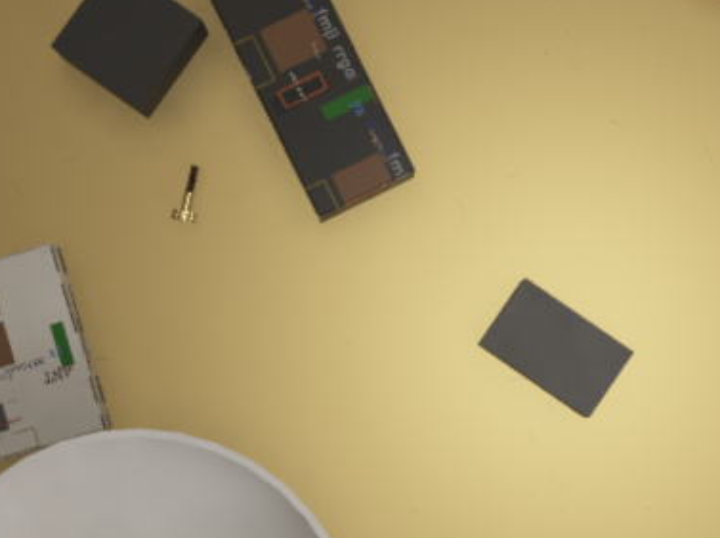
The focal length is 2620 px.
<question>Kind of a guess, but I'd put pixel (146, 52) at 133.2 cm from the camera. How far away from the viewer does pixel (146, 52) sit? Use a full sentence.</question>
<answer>In camera coordinates, pixel (146, 52) has a depth of 99.8 cm.</answer>
